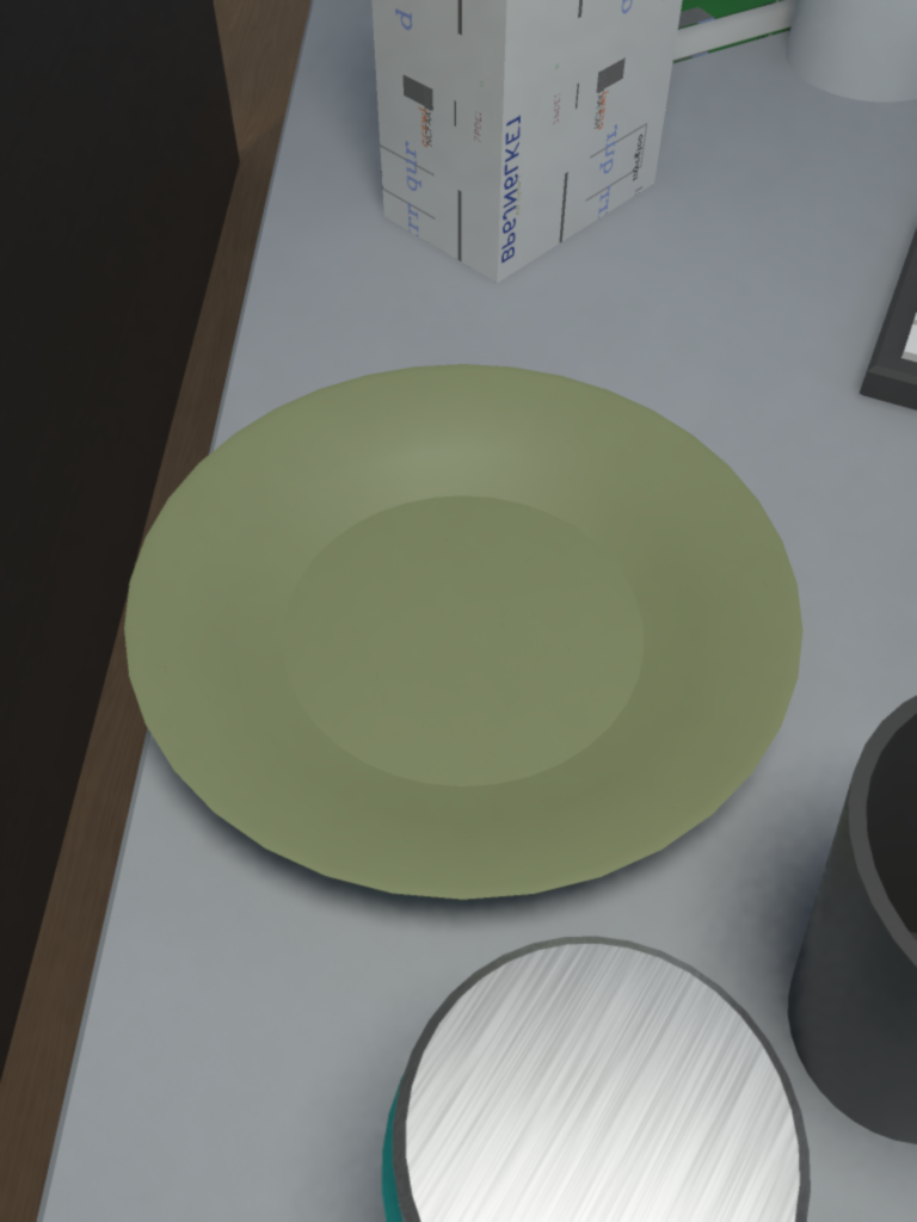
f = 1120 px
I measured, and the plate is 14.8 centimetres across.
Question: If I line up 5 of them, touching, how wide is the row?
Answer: 74 centimetres

